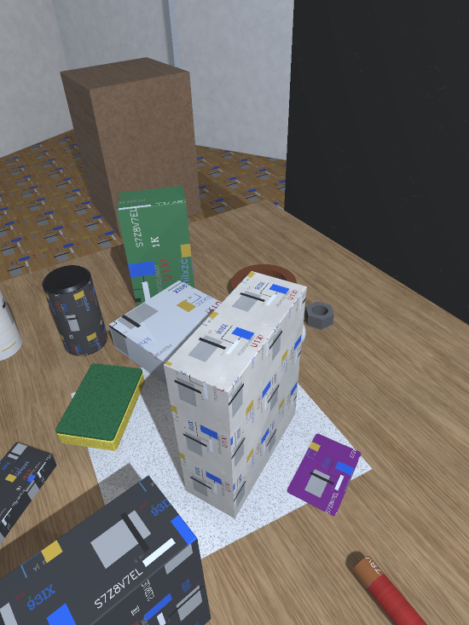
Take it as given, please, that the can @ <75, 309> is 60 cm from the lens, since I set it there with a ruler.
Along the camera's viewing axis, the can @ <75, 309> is 60 cm out.
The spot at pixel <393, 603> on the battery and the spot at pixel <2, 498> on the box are 39 cm apart.
